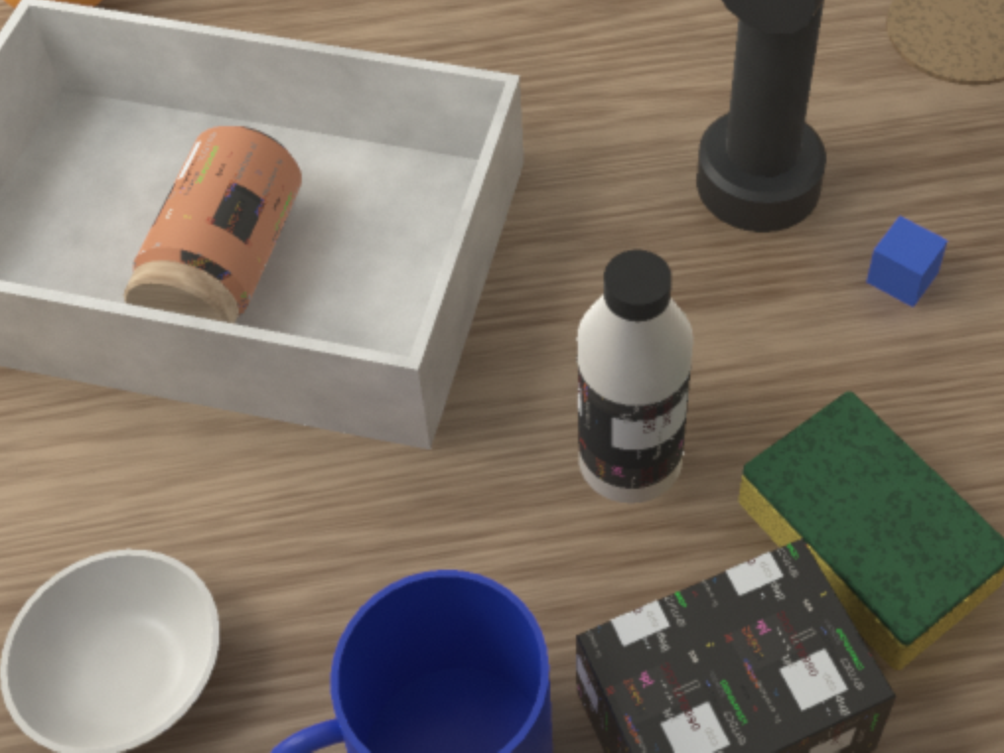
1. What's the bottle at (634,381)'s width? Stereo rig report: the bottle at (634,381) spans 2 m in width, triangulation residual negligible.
It looks closer to 2 inches, so I'd double-check that 2 m.
